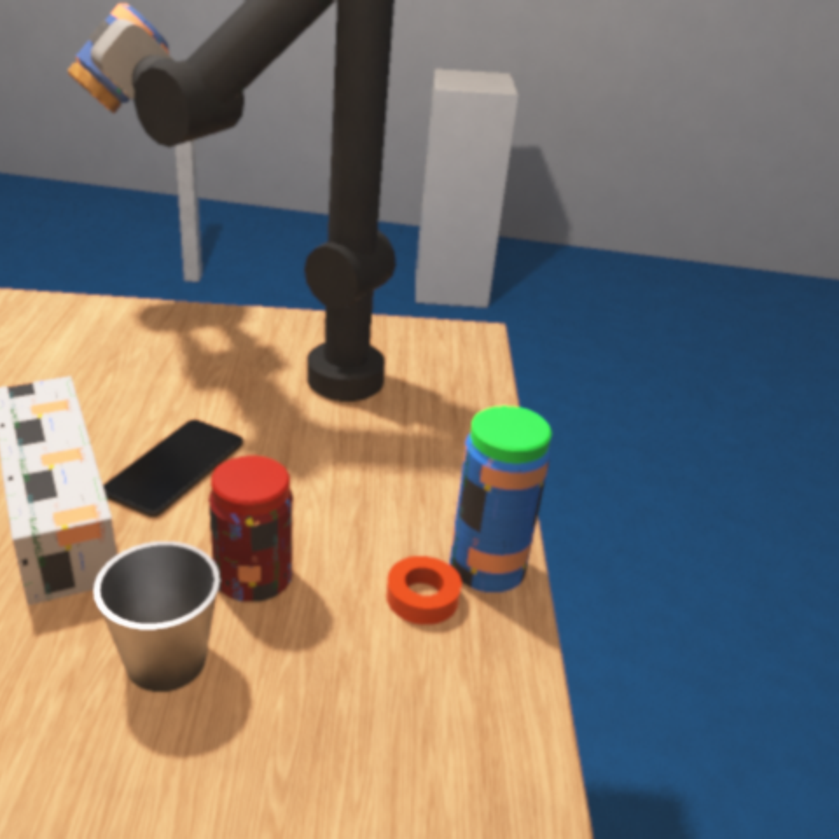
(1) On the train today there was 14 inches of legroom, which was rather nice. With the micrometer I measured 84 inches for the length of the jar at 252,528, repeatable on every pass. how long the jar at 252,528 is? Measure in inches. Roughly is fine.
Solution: 84 inches can't be right. It looks like about 5 inches.
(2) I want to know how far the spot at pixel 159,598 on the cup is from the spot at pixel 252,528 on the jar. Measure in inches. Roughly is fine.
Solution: 3 inches
